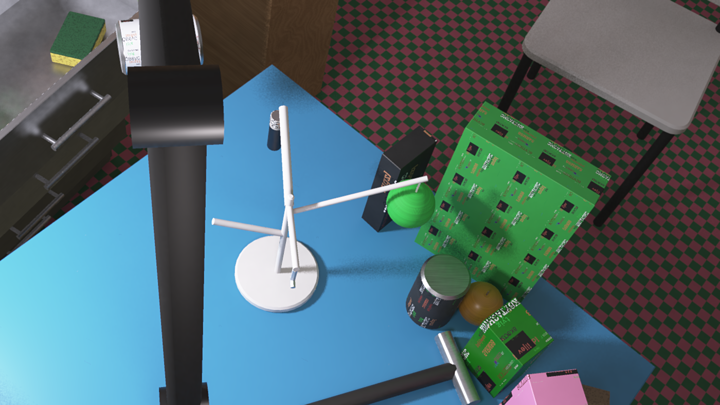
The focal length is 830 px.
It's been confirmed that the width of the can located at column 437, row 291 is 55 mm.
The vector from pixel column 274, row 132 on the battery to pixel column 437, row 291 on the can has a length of 248 mm.
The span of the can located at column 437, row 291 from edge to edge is 55 mm.
